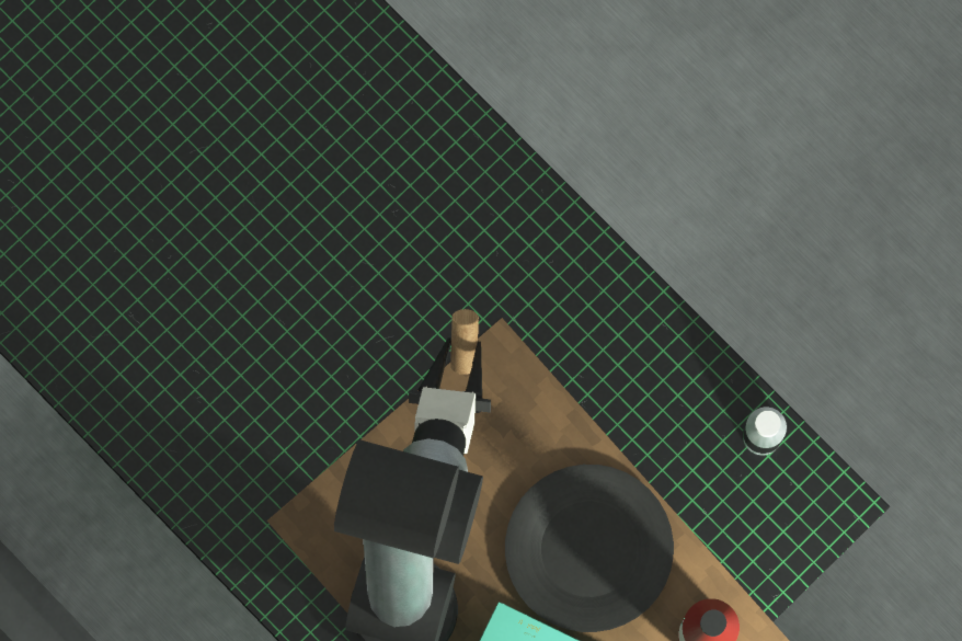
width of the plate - 0.2 m
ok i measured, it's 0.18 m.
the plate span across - 0.18 m
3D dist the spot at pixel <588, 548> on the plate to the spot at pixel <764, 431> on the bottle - 0.23 m
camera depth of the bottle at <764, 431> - 3.43 m
